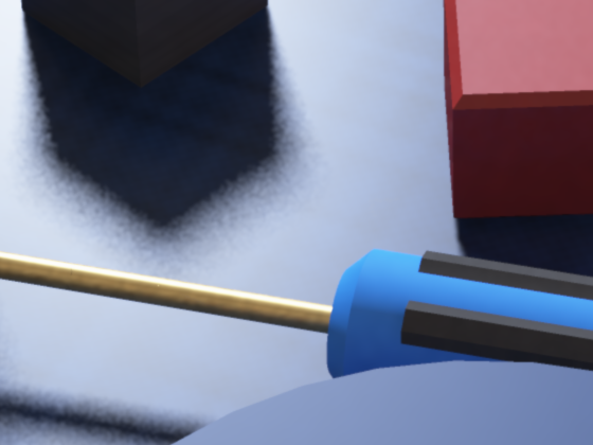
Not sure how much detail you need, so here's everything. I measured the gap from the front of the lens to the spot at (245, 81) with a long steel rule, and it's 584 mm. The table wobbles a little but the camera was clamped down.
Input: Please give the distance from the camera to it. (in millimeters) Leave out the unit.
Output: 584
